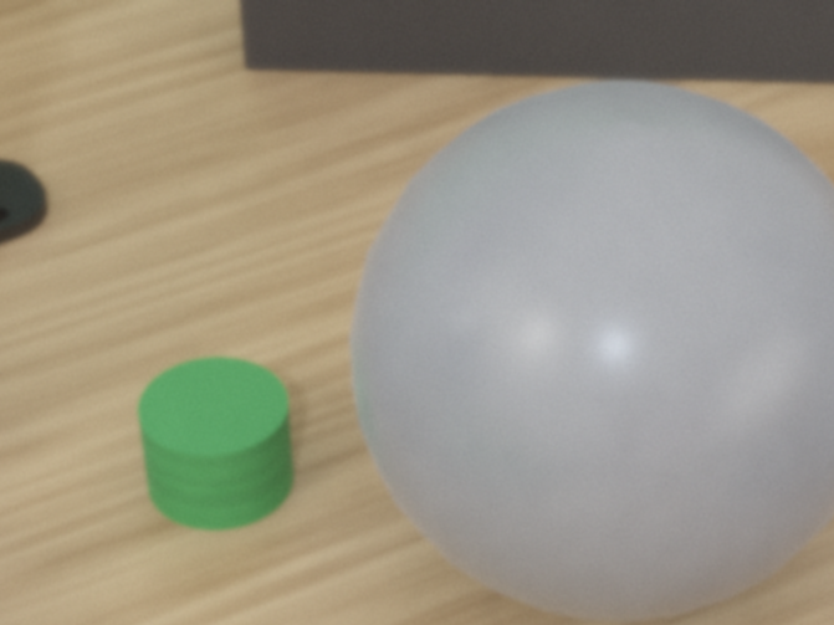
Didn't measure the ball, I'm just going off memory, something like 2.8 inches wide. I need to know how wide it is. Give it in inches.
2.6 inches
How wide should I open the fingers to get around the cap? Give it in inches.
0.8 inches
